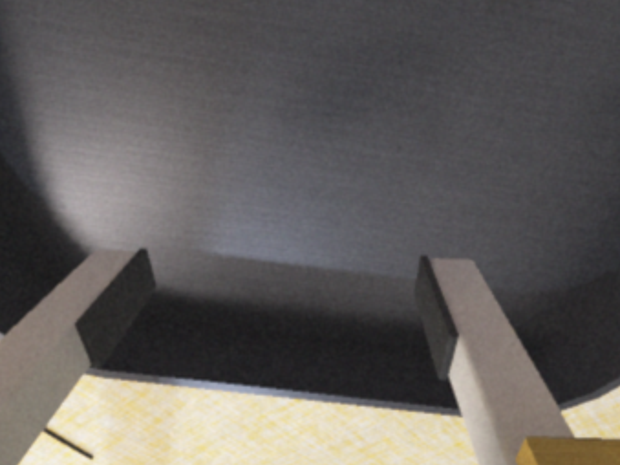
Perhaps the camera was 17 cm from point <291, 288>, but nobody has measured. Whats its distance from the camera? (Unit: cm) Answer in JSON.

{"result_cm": 18.6}

